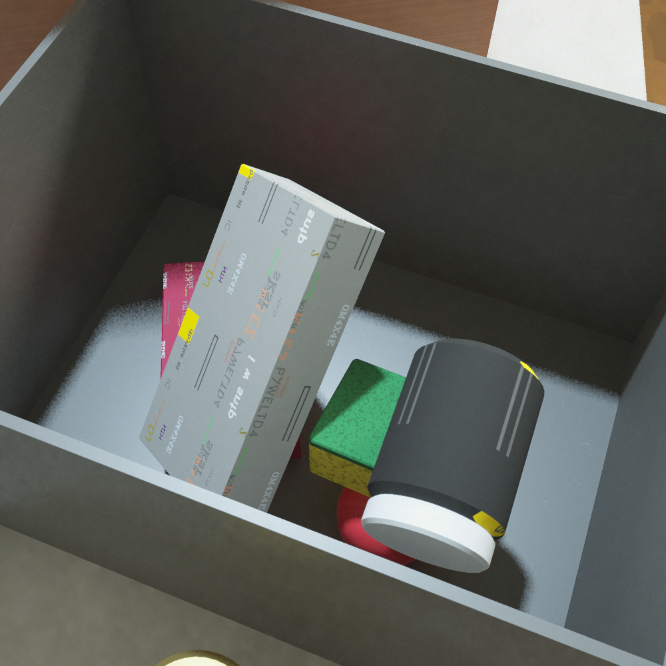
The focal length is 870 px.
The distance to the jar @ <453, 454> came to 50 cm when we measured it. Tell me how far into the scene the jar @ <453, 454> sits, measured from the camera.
50 cm
